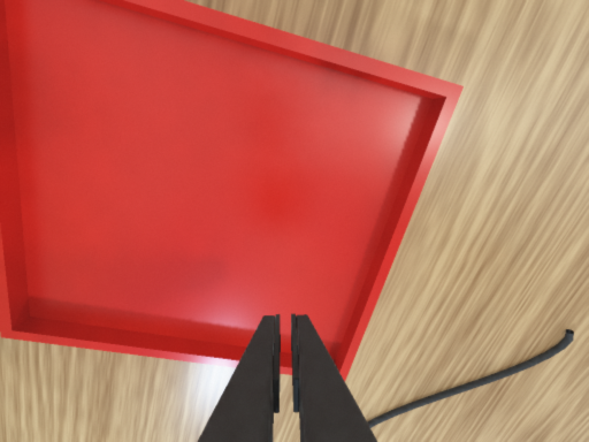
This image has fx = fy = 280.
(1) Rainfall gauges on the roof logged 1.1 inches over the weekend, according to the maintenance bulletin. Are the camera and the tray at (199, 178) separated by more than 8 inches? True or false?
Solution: false
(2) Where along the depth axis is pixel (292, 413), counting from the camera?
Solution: 9.8 inches
